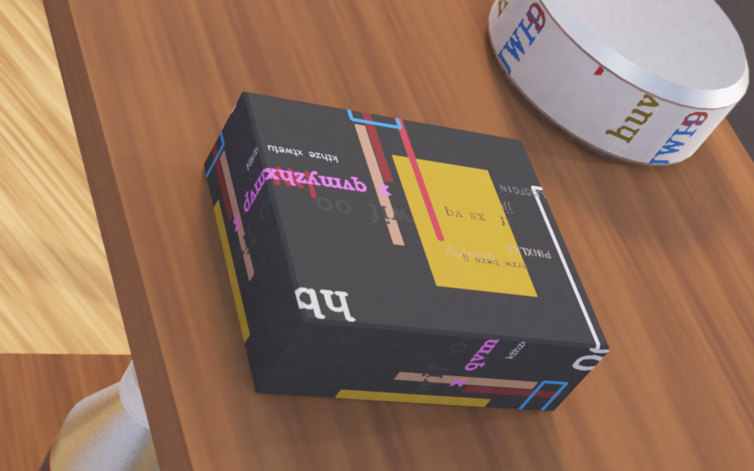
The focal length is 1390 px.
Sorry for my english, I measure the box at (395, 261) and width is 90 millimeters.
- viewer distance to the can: 428 millimeters
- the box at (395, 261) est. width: 90 millimeters
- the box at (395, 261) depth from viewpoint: 328 millimeters
